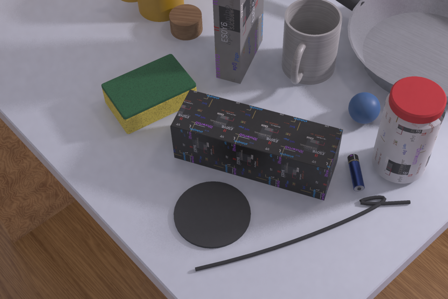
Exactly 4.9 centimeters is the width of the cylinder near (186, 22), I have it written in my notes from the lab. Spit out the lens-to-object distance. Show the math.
Physical size ≈ 4.9 cm (given)
Edge pixels: (169, 23), (202, 21)
Size in pixels = √((202 - 169)² + (23 - 21)²) = 33 px
Focal length ≈ 690 px
Depth = focal length × physical size / size in pixels = 690 × 4.9 / 33 = 102.5 cm
